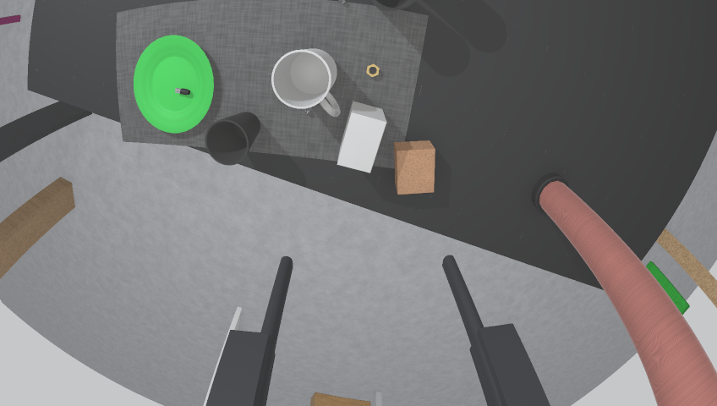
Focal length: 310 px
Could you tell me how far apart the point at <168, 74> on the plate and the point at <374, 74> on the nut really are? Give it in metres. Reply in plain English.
The straight-line distance between the point at <168, 74> on the plate and the point at <374, 74> on the nut is 0.376 meters.
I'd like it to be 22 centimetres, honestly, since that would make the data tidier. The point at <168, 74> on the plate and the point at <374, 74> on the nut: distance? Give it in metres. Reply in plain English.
The Euclidean distance from the point at <168, 74> on the plate to the point at <374, 74> on the nut measures 0.376 meters.
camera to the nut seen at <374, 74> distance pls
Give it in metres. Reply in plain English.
The distance from the camera to the nut seen at <374, 74> is 0.46 meters.
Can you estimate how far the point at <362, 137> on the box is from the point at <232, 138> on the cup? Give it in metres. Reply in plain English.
The distance from the point at <232, 138> on the cup to the point at <362, 137> on the box is 0.237 meters.
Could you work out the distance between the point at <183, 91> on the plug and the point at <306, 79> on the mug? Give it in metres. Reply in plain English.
Straight-line distance, the point at <183, 91> on the plug to the point at <306, 79> on the mug: 0.228 meters.
